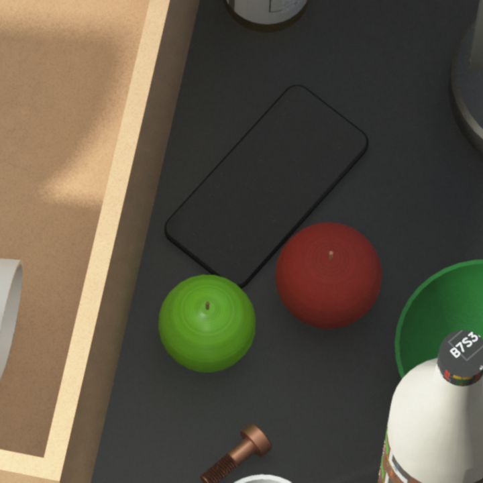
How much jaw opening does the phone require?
0.07m.
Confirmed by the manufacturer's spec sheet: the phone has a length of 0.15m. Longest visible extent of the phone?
0.15m.
